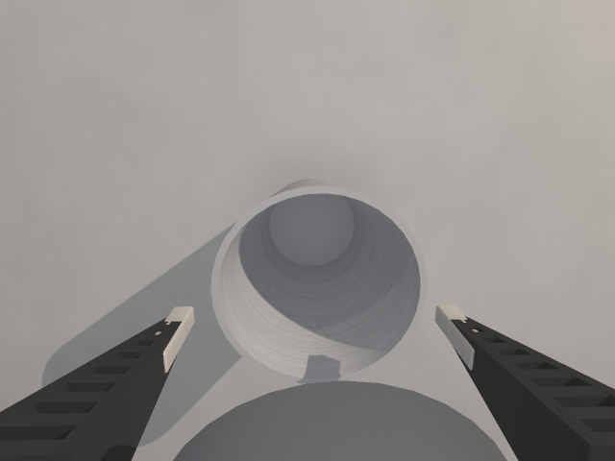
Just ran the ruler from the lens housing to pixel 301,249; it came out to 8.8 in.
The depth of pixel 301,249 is 8.8 in.
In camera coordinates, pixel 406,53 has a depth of 7.8 in.
